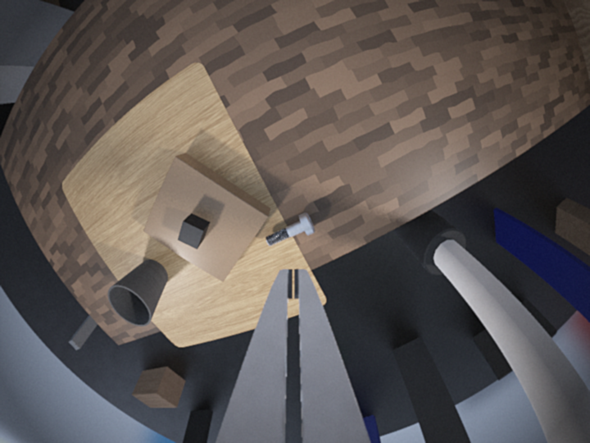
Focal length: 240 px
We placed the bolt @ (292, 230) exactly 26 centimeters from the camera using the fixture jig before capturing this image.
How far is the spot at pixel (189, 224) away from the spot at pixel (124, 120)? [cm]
15.9 centimeters
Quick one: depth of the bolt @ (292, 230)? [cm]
26 centimeters
